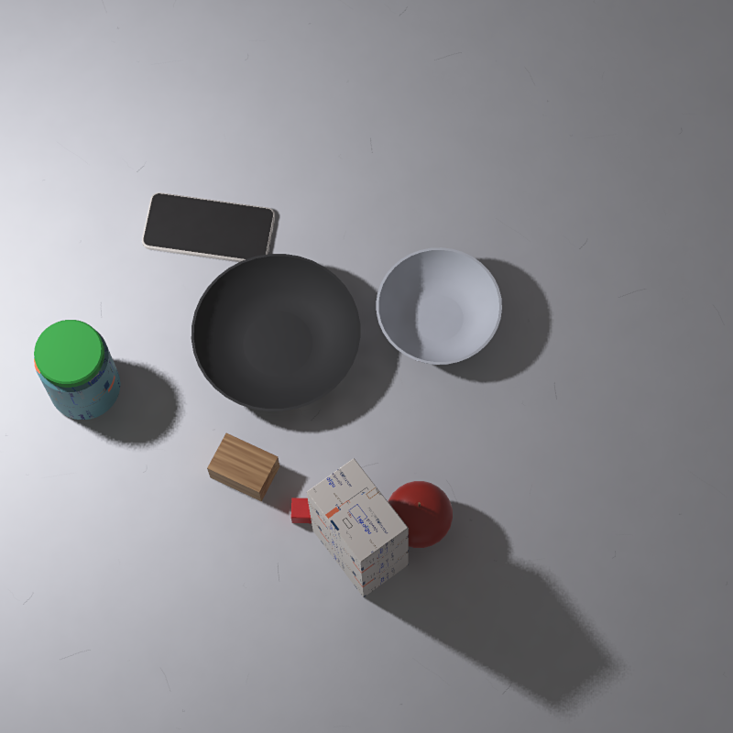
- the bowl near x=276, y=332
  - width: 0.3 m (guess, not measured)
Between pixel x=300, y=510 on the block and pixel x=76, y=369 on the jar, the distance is 0.3 m.
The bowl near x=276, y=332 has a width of 0.2 m.
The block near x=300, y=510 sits 2.1 m from the camera.
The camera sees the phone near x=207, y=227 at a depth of 2.3 m.
